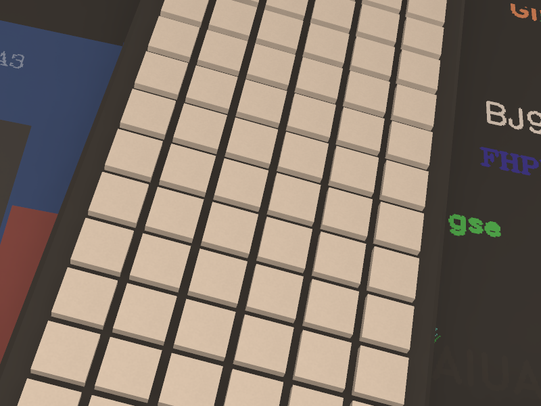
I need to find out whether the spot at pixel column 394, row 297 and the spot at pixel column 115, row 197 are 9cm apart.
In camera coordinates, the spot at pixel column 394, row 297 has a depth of 31cm.
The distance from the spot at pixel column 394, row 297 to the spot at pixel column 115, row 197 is 10cm.
